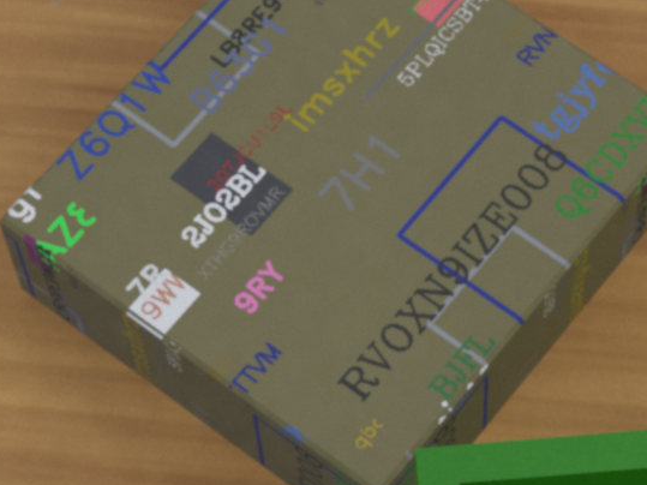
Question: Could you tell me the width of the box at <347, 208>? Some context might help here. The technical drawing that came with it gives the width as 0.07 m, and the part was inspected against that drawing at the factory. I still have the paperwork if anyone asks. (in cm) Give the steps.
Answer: True size ≈ 7.0 cm (your figure)
No estimate is needed, so the answer is 7.0 cm.
